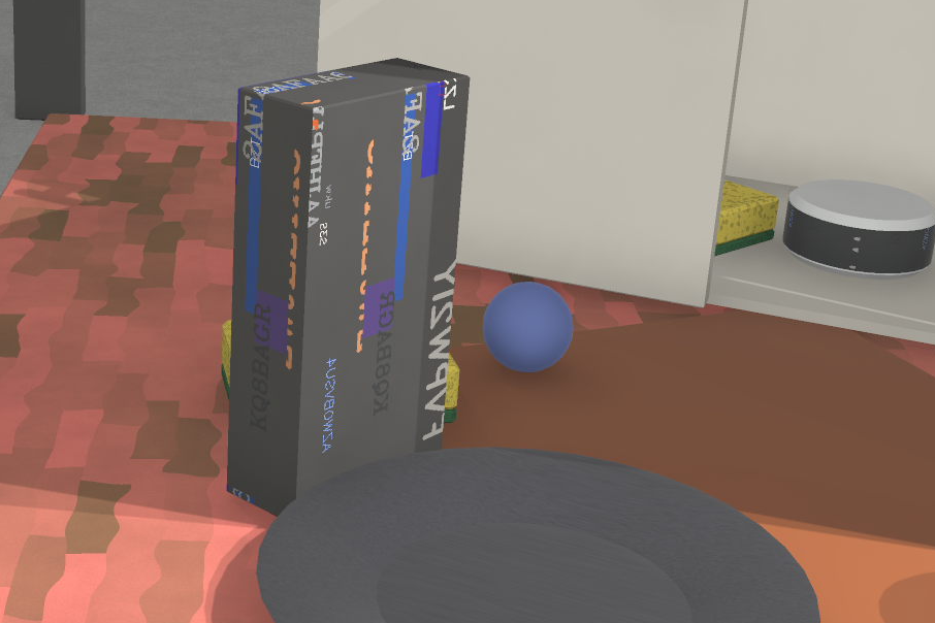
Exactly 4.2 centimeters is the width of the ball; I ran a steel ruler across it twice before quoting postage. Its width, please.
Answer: 4.2 centimeters
